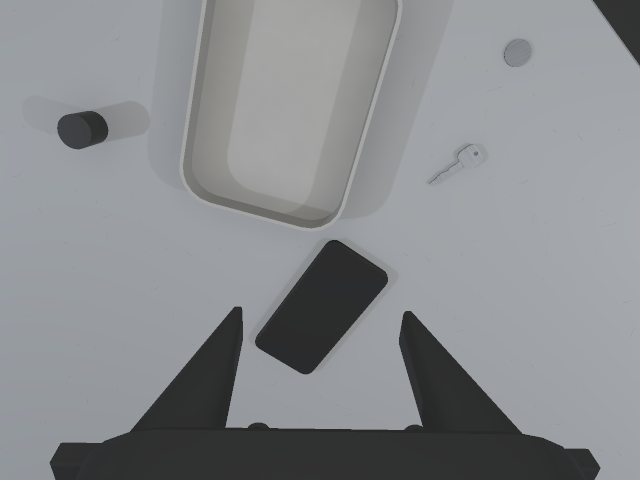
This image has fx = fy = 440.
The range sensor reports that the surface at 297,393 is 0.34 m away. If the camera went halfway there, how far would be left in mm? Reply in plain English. That comes to 170 millimetres.
